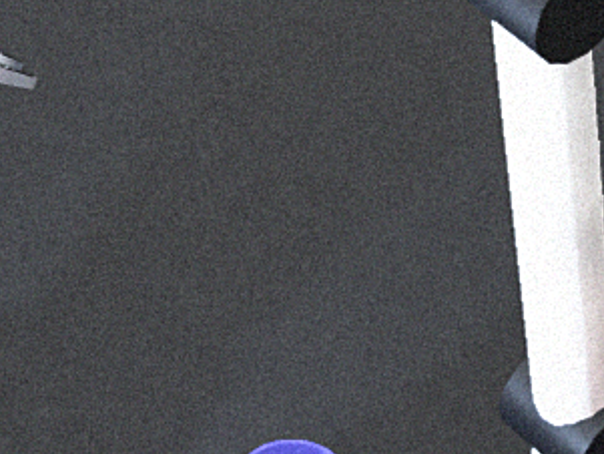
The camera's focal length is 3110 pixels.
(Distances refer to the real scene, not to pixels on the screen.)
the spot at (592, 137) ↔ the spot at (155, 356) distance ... 0.55 m
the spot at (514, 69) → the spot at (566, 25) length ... 0.06 m
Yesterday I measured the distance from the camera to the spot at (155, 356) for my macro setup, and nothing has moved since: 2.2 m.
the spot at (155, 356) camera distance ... 2.2 m
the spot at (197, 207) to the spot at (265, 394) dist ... 0.2 m
